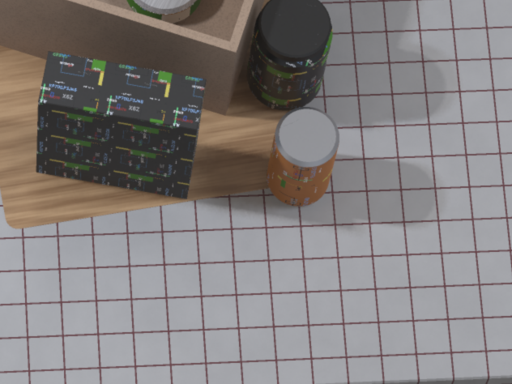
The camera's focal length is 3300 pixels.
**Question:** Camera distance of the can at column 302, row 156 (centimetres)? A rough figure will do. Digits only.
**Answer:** 334

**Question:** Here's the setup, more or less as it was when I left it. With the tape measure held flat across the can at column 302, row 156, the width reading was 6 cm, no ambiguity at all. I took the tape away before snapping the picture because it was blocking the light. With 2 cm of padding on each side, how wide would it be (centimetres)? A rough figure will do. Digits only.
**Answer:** 10

